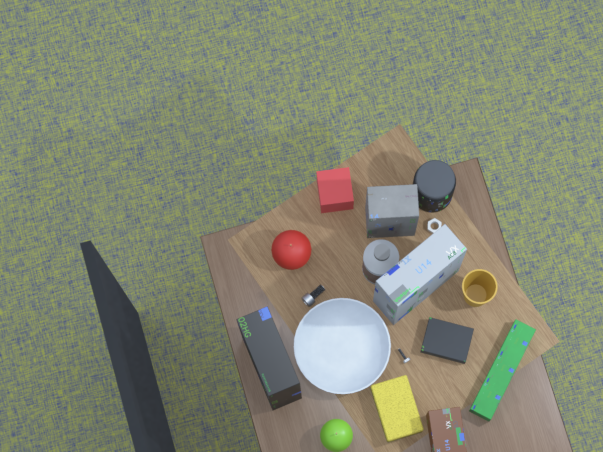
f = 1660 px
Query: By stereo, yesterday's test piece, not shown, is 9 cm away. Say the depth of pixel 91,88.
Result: 393 cm
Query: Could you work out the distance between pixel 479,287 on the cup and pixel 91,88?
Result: 121 cm
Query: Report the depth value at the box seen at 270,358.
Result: 293 cm
